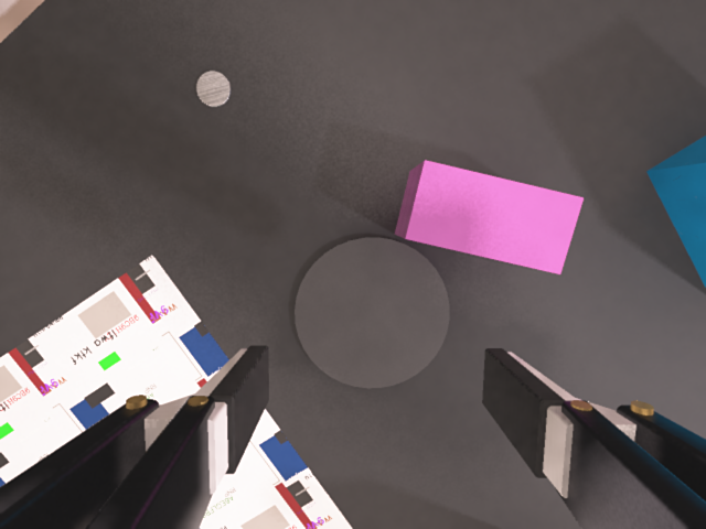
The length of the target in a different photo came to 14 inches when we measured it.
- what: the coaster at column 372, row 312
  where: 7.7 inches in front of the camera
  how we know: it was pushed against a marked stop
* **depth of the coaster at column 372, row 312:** 7.7 inches.
